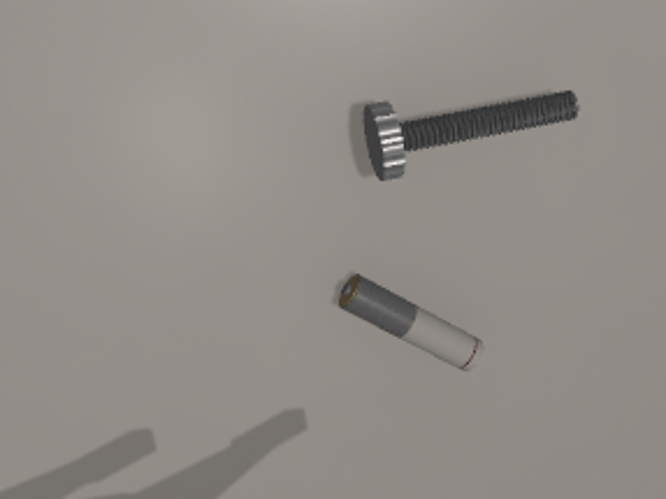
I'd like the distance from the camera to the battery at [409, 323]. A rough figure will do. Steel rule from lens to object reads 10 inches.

10 inches

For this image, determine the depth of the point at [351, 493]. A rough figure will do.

Roughly 11 inches

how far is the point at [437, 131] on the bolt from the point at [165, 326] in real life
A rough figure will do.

Roughly 4 inches

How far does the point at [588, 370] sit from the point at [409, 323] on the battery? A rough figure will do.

Roughly 3 inches

